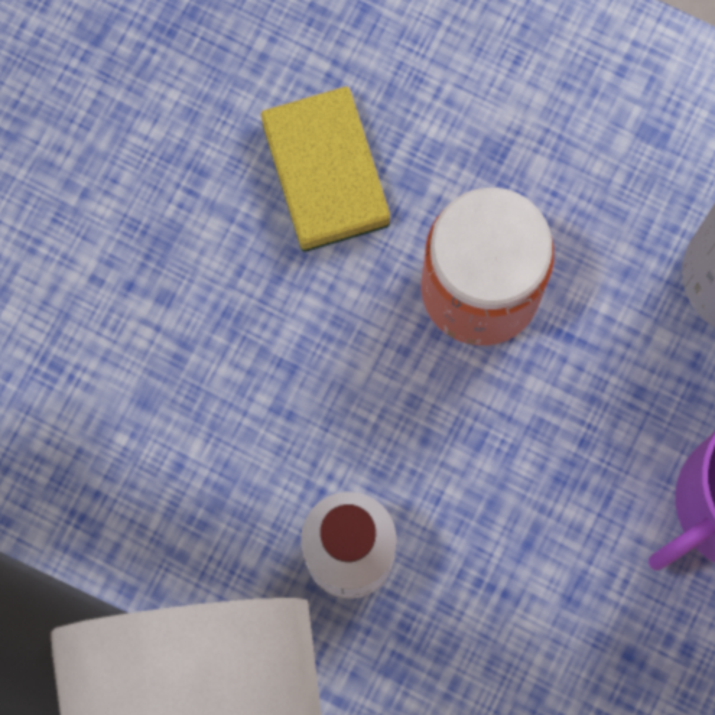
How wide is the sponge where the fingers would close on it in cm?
5.6 cm
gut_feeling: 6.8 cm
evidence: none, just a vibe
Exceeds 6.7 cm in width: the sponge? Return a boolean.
False
